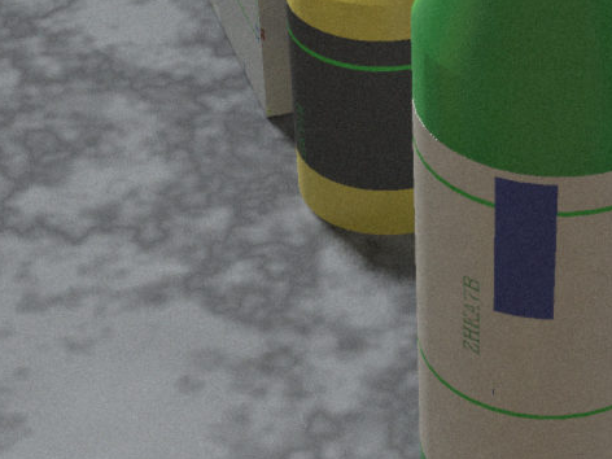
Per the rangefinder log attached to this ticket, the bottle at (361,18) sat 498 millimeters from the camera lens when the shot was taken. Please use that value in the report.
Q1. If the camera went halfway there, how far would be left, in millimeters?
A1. 249 millimeters

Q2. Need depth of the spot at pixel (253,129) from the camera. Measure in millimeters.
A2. 582 millimeters

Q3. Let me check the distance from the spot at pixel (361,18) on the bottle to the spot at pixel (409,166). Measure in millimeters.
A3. 47 millimeters

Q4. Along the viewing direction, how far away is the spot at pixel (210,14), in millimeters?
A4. 633 millimeters

